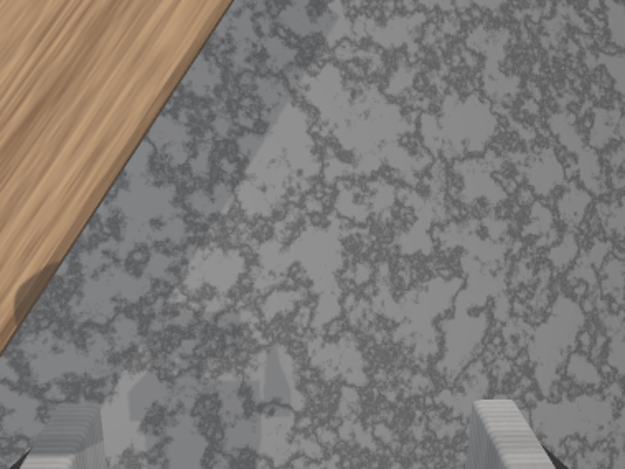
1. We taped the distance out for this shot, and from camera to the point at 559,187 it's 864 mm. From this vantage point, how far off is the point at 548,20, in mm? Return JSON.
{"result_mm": 866}
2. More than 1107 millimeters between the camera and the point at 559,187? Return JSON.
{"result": false}
